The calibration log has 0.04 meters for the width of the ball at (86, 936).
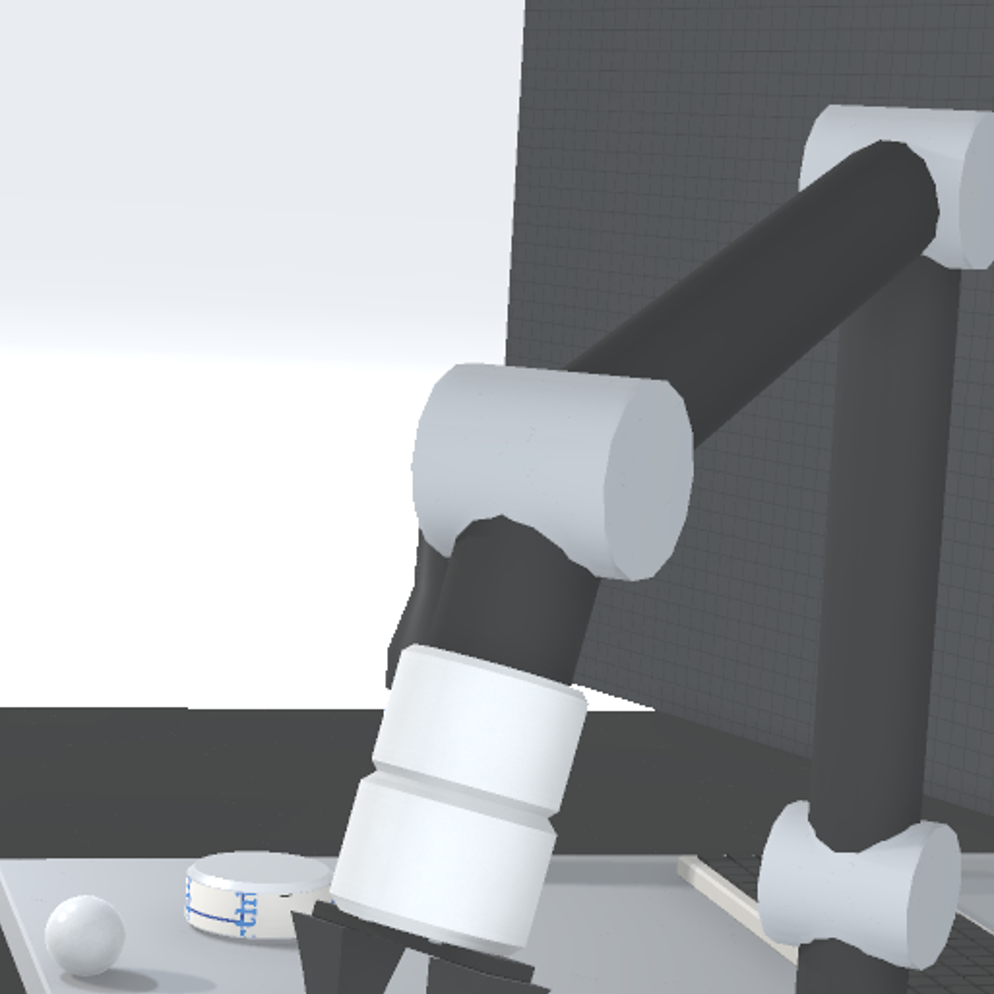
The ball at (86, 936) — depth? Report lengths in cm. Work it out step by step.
Actual size ~ 4.0 cm (as stated)
Edges: (45, 935), (124, 935)
Size in the image = 124 - 45 = 79 px
Focal length ~ 3030 px
Depth = focal length * actual size / size in the image = 3030 * 4.0 / 79 = 153.4 cm
